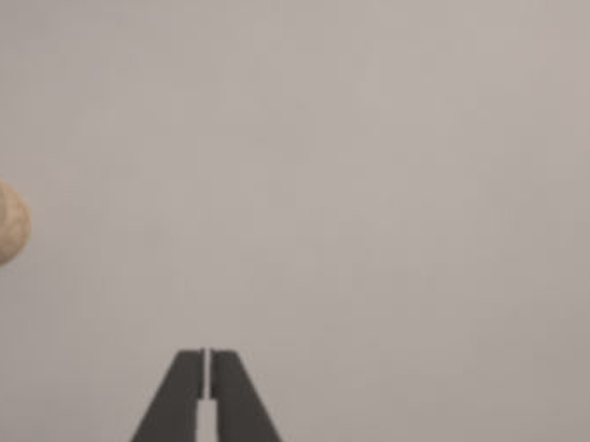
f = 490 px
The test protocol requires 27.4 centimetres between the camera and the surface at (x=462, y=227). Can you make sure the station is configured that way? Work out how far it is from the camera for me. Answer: 22.3 centimetres
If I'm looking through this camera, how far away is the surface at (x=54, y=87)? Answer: 17.9 centimetres
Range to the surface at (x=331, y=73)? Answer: 21.4 centimetres
